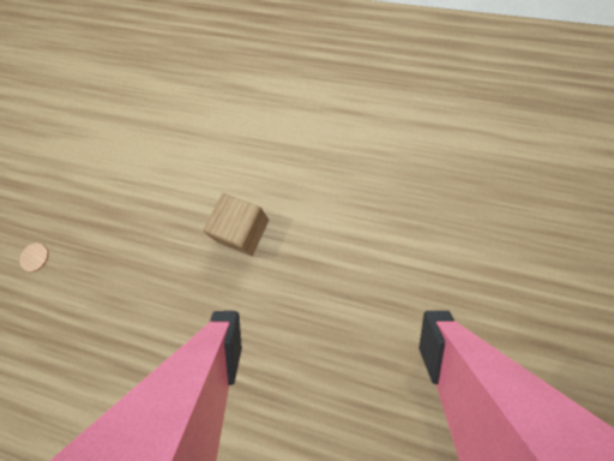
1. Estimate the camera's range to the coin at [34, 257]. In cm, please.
30.1 centimetres
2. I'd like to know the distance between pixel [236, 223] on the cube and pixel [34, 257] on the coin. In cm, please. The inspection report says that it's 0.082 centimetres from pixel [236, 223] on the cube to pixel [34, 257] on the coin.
0.082 centimetres can't be right. It looks like about 16.8 centimetres.
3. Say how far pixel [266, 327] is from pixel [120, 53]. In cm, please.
27.4 centimetres
